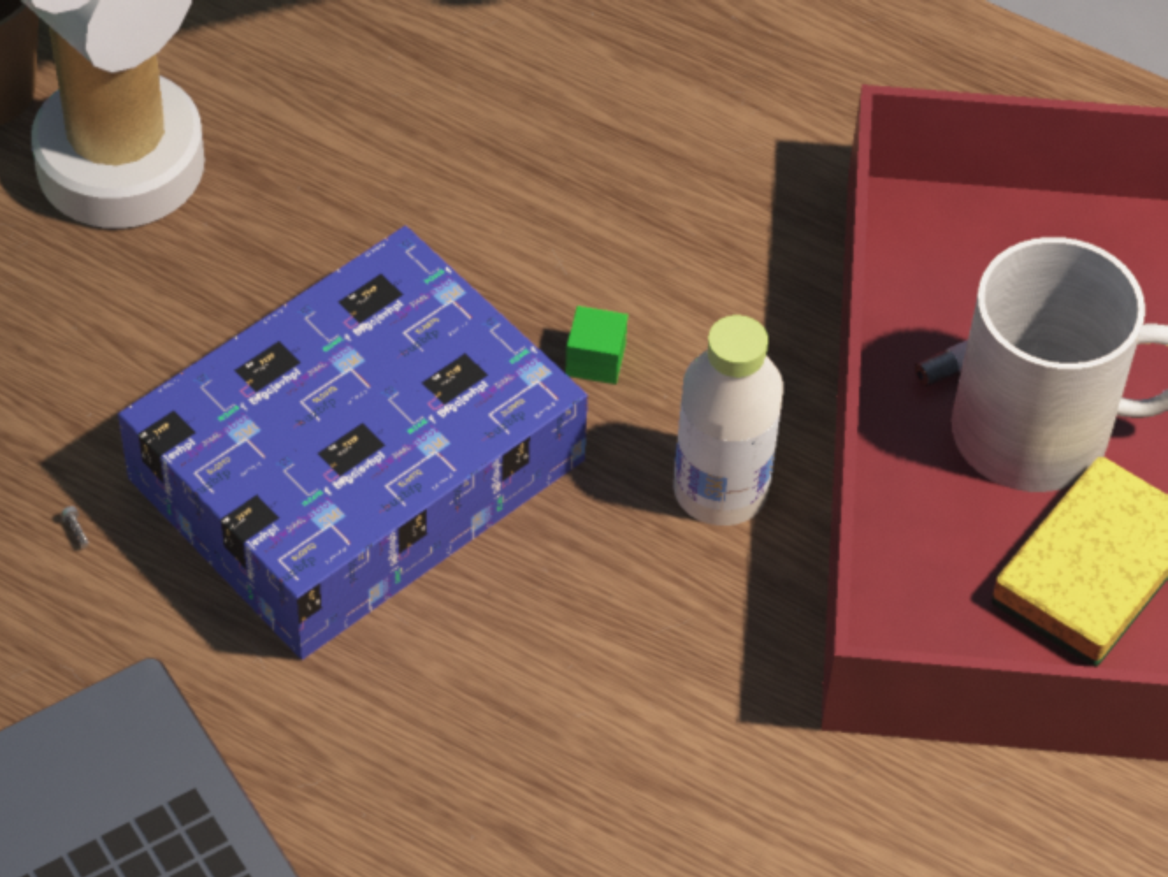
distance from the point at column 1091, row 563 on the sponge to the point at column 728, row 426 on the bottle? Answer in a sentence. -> The vector from the point at column 1091, row 563 on the sponge to the point at column 728, row 426 on the bottle has a length of 0.7 ft.
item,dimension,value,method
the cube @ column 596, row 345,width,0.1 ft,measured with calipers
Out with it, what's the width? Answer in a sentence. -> Width-wise, the cube @ column 596, row 345 comes in at 0.1 ft.
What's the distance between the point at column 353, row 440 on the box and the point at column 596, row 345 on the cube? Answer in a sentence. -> From the point at column 353, row 440 on the box to the point at column 596, row 345 on the cube it is 0.5 ft.
